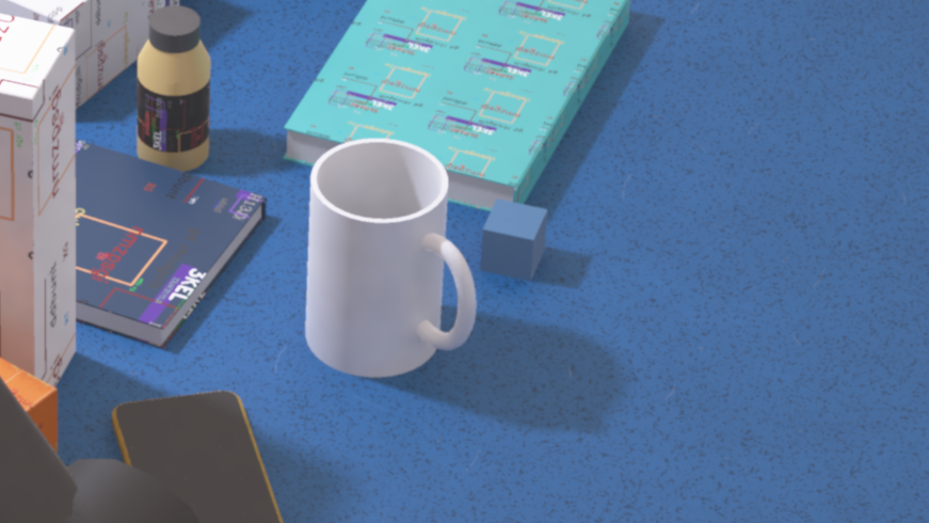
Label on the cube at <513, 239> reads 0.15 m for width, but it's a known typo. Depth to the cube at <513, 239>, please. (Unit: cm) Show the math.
Real size ~ 3.7 cm
Edges: (482, 233), (544, 246)
Size in the image = sqrt((544 - 482)**2 + (246 - 233)**2) = 63 px
Focal length ~ 4930 px
Distance from the camera = focal length * real size / size in the image = 4930 * 3.7 / 63 = 289.5 cm
